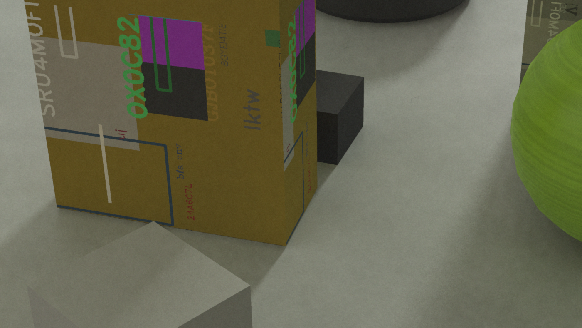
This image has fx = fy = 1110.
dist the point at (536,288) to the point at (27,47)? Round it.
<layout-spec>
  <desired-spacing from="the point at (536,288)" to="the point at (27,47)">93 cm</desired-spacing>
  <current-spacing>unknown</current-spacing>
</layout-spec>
28 cm
